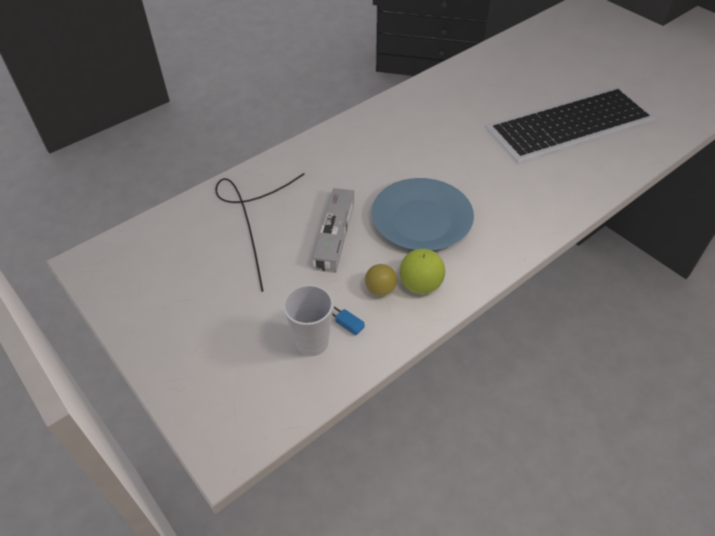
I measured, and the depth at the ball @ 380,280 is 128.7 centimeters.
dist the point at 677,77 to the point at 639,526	138.6 centimeters.
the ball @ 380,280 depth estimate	128.7 centimeters.
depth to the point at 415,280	128.3 centimeters.
